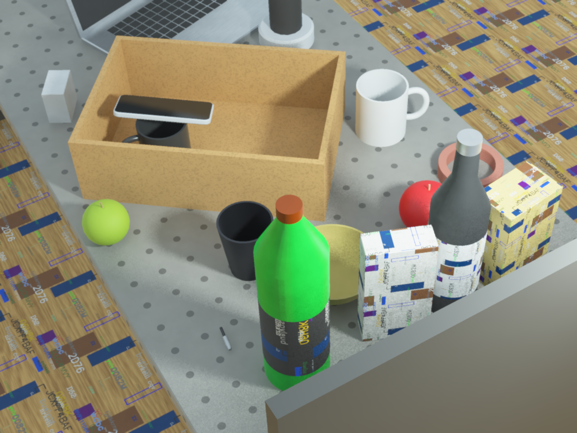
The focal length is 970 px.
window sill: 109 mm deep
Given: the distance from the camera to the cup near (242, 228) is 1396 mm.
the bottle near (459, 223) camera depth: 1199 mm
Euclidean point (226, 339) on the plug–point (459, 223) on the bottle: 355 mm
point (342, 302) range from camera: 1316 mm
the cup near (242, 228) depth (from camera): 1396 mm
